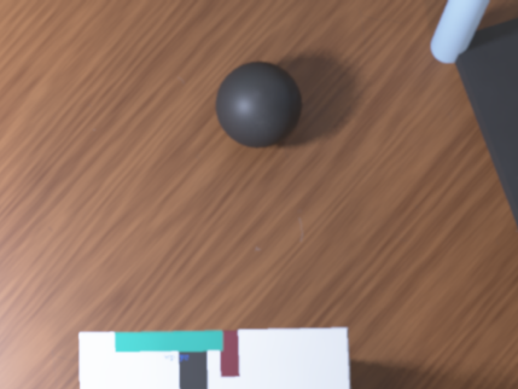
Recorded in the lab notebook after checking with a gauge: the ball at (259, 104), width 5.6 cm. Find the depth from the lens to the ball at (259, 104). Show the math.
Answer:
Real span = 5.6 cm (as stated)
Edges: (215, 105), (301, 105)
Apparent span = 301 - 215 = 86 px
Focal length ≈ 2090 px
Depth = focal length · real span / apparent span = 2090 · 5.6 / 86 = 136.1 cm
